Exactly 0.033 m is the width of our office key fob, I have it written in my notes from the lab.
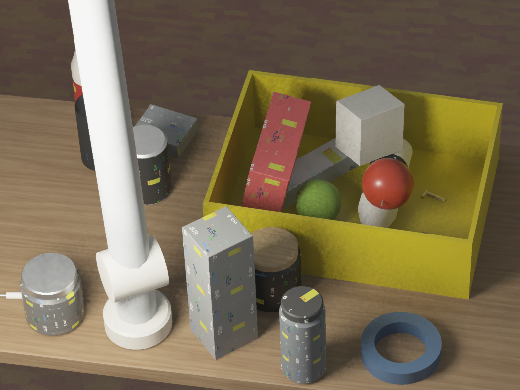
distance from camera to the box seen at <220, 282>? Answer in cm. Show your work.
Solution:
Real size: about 10.1 cm
Edge pixels: (186, 286), (255, 280)
Size in the image = sqrt((255 - 186)^2 + (286 - 280)^2) = 69 px
Focal length: about 2050 px
Depth = focal length * real size / size in the image = 2050 * 10.1 / 69 = 300.1 cm
